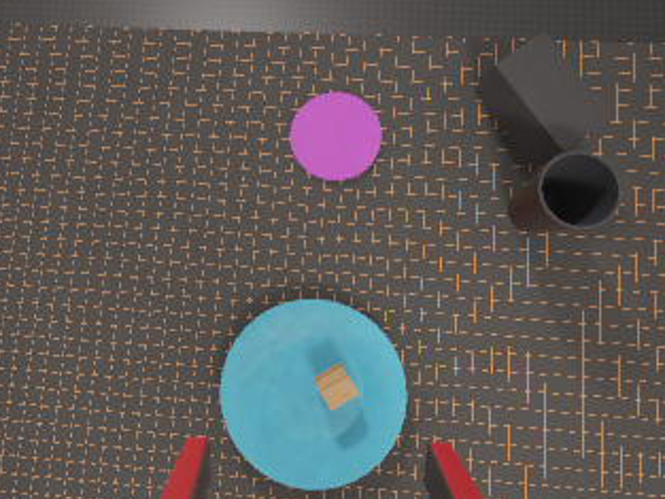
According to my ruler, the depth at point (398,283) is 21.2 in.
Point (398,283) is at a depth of 21.2 in.
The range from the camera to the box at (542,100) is 20.1 in.
